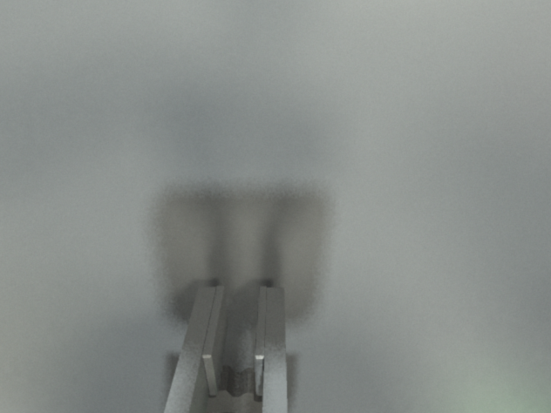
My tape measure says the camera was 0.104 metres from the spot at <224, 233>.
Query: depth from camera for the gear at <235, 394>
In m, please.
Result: 0.138 metres
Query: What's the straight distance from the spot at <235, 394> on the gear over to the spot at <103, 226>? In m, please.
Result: 0.091 metres
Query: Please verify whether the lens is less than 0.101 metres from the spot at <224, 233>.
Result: No
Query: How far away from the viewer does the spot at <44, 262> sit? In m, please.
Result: 0.109 metres
